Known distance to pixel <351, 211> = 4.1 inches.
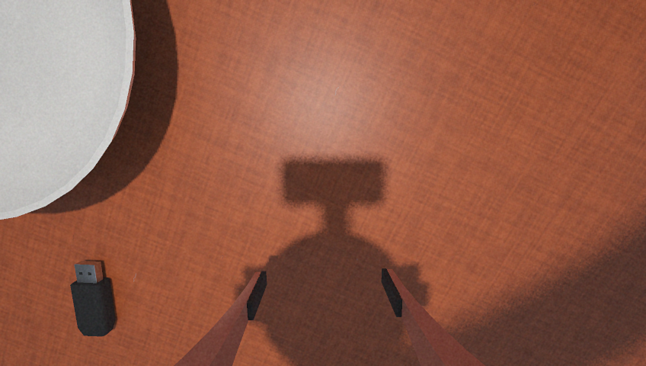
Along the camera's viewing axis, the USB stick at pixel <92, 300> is 4.2 inches out.
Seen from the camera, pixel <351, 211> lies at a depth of 4.1 inches.
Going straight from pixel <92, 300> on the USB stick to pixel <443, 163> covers 6.5 inches.
